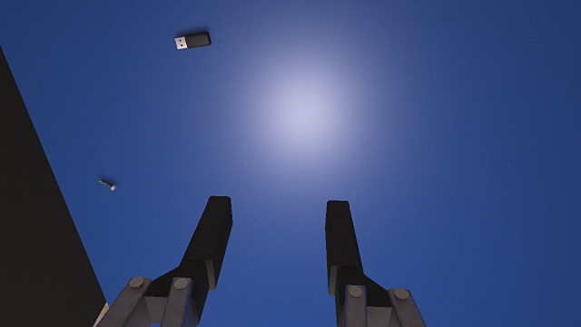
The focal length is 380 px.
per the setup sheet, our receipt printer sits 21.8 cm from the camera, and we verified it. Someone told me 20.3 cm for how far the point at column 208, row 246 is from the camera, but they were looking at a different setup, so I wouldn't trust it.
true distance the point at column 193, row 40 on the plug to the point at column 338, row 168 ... 23.6 cm.
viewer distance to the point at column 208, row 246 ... 14.6 cm.
